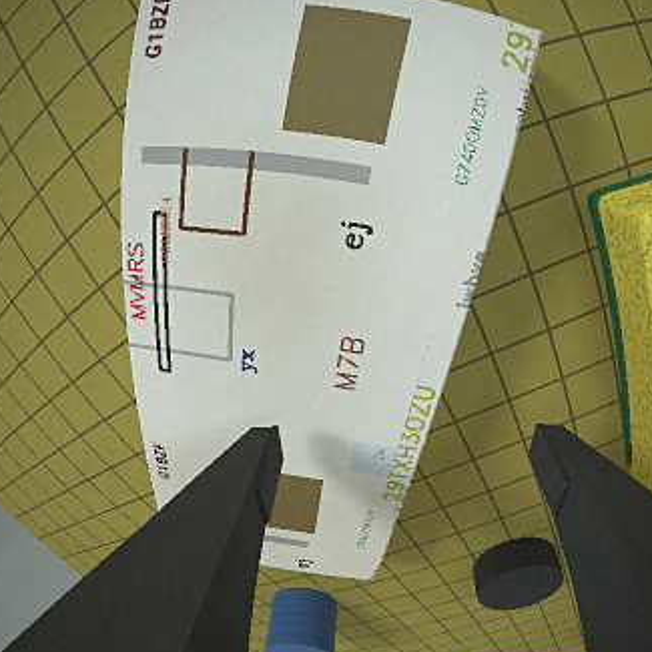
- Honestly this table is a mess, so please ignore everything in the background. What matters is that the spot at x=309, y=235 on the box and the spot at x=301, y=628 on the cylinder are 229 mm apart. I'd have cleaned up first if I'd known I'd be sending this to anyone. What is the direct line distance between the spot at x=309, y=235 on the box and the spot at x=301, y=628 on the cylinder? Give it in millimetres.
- 229 mm
